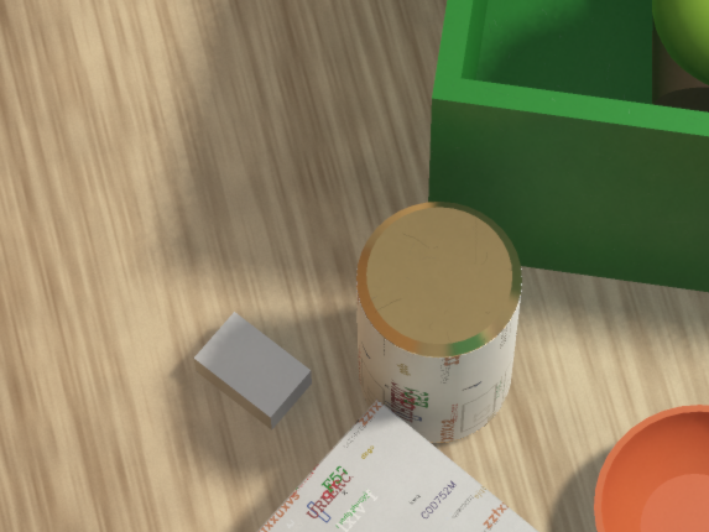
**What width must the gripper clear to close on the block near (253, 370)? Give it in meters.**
0.03

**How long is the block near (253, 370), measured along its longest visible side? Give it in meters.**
0.05

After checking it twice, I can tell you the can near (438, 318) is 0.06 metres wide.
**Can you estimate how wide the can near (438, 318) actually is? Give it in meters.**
0.06

